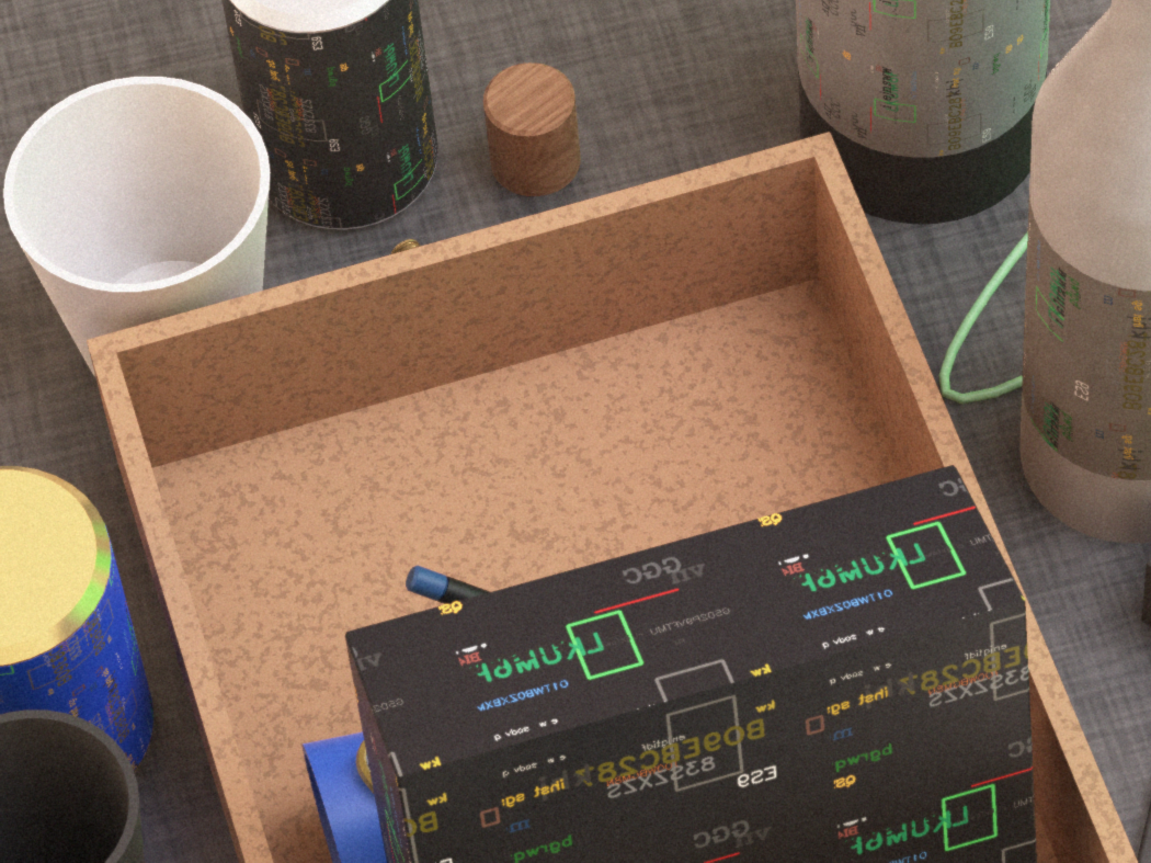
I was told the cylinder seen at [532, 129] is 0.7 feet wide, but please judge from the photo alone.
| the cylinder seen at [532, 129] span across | 0.1 feet |
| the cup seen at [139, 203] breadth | 0.3 feet |
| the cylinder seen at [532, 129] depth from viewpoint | 5.5 feet |
